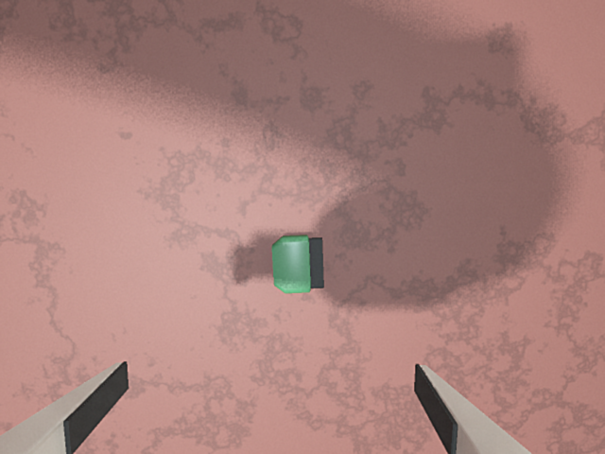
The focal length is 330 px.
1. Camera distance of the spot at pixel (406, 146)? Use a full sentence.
Measured from the camera, the spot at pixel (406, 146) is 7.2 in away.
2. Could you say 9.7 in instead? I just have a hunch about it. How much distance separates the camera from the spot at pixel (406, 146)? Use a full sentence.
The z-distance from the camera to the spot at pixel (406, 146) is 7.2 in.
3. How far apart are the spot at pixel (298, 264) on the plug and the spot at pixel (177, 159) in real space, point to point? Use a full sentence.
Measured in 3D, the distance from the spot at pixel (298, 264) on the plug to the spot at pixel (177, 159) is 3.5 in.
